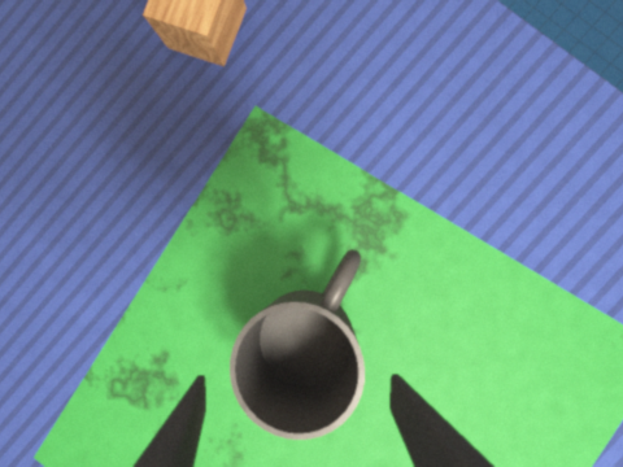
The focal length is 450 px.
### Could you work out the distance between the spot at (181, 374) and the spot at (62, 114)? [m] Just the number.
0.225

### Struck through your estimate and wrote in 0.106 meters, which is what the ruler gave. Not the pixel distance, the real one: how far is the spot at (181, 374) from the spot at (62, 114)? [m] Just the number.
0.106

